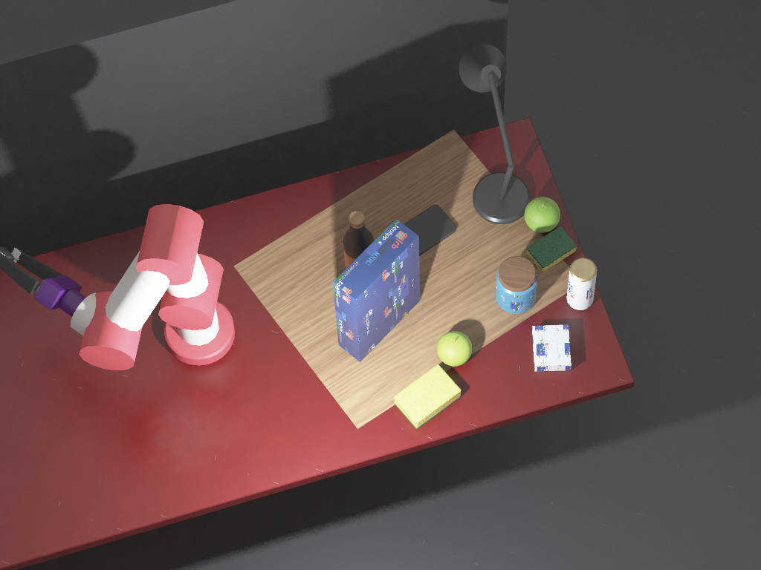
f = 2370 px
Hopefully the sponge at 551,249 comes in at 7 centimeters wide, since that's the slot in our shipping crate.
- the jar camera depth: 463 centimeters
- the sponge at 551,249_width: 6 centimeters
